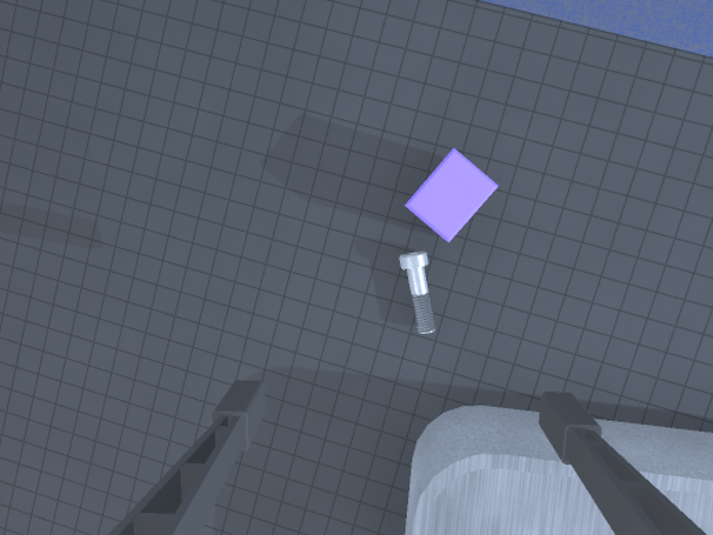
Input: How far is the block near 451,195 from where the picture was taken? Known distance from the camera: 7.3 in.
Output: 7.3 in
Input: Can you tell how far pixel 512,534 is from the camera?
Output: 9.3 in
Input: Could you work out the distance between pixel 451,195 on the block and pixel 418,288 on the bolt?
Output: 2.1 in
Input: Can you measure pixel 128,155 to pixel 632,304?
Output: 10.6 in
